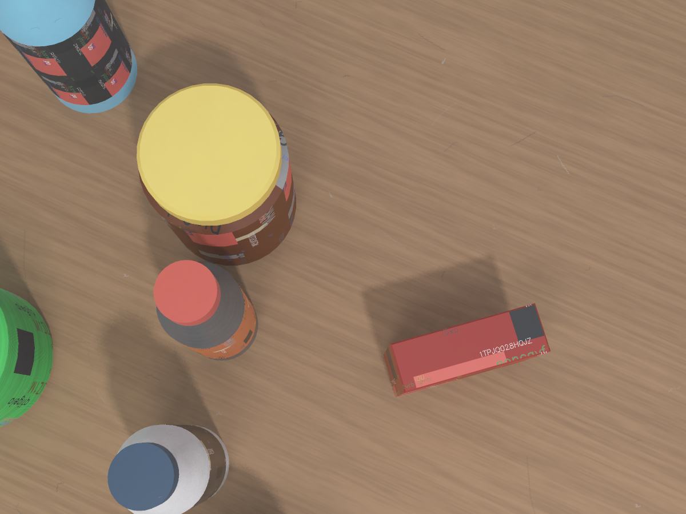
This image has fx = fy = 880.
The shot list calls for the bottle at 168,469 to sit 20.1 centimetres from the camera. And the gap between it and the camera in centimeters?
about 39.6 centimetres
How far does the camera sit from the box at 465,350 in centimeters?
about 47.4 centimetres
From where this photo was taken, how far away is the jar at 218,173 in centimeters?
about 44.7 centimetres
